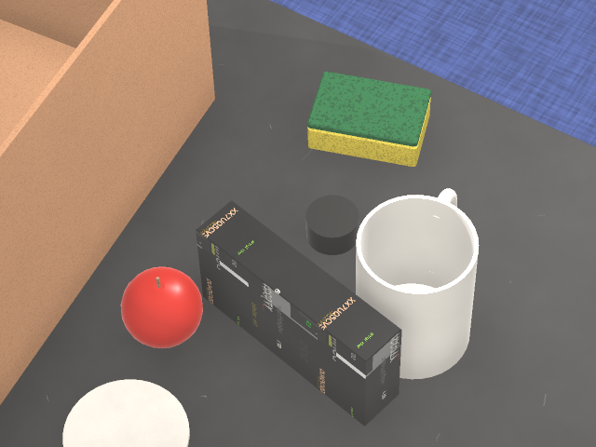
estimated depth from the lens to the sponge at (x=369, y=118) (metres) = 1.4
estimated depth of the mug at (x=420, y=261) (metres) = 1.3
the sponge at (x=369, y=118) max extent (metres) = 0.1
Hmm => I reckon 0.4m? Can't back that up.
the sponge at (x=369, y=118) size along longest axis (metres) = 0.1
